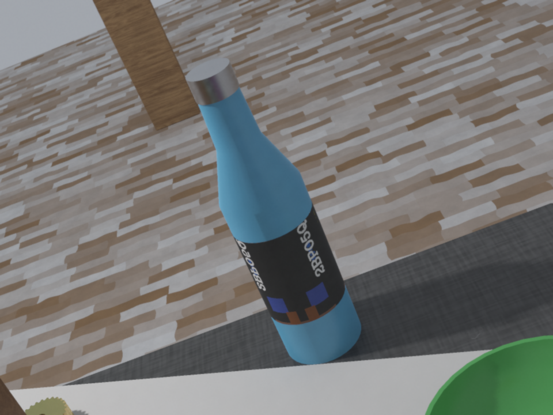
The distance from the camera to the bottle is 556 millimetres.
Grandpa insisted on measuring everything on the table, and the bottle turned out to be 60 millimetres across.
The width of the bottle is 60 millimetres.
